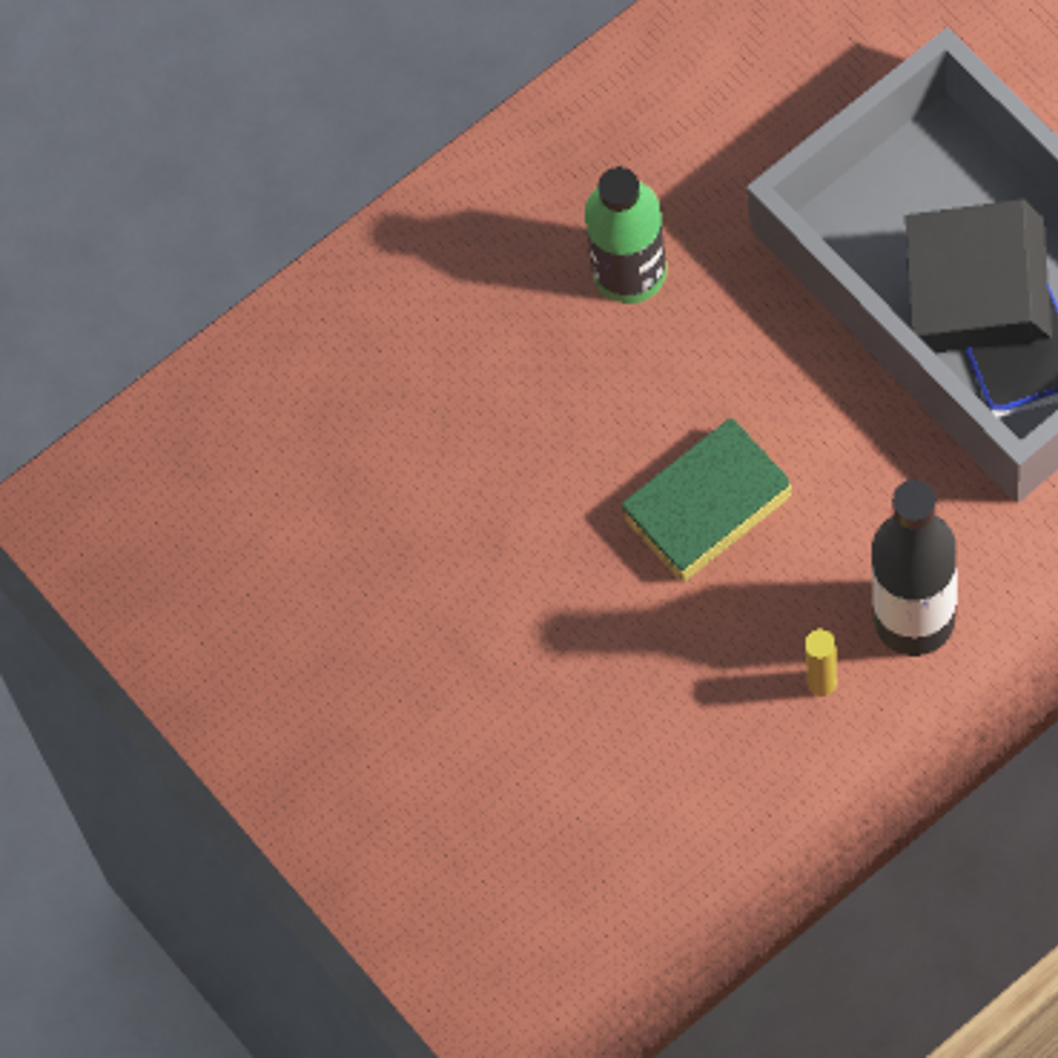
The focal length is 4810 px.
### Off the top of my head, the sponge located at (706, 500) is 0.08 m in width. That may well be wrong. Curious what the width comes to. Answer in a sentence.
Edge to edge, the sponge located at (706, 500) spans 0.07 m.

